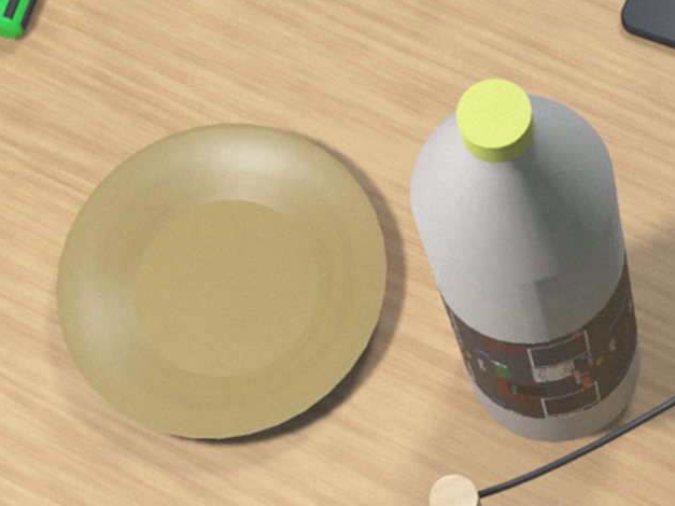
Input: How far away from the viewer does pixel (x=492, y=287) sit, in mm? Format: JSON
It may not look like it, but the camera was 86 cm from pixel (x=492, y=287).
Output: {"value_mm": 860}
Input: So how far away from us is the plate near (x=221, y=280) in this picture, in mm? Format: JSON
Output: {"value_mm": 1067}
